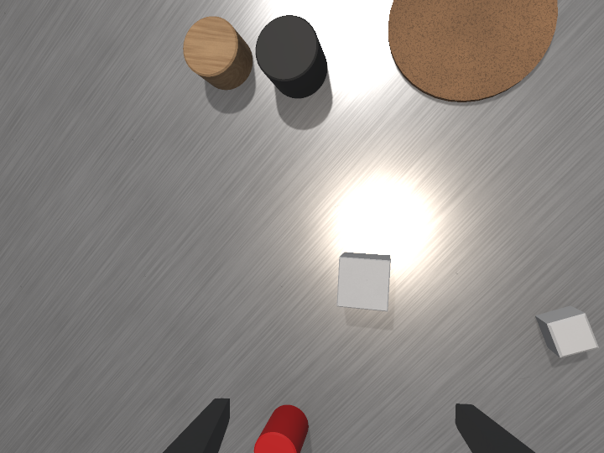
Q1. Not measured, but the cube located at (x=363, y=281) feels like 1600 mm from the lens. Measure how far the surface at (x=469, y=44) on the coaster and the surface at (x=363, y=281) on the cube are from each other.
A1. Taking depth into account, the surface at (x=469, y=44) on the coaster and the surface at (x=363, y=281) on the cube are 158 mm apart.

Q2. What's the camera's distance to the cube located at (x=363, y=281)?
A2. Seen from the camera, the cube located at (x=363, y=281) lies at a depth of 227 mm.

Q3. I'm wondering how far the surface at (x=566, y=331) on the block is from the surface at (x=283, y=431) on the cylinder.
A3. The direct distance between the surface at (x=283, y=431) on the cylinder and the surface at (x=566, y=331) on the block works out to 174 mm.

